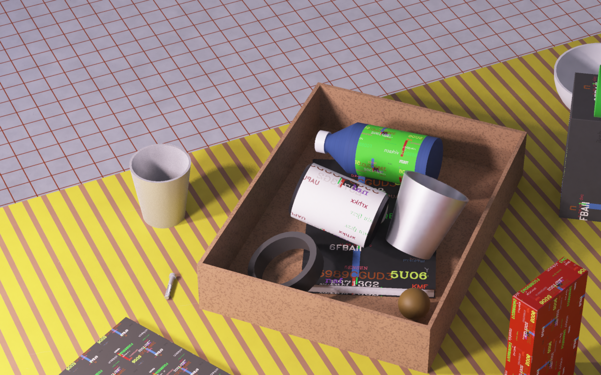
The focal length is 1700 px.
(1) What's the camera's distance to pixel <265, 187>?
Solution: ~2.24 m
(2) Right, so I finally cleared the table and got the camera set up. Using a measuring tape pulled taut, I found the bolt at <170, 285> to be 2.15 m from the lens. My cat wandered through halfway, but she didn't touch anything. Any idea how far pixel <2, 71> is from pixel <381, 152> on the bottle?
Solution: ~1.75 m
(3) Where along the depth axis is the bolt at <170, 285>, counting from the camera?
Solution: 2.15 m
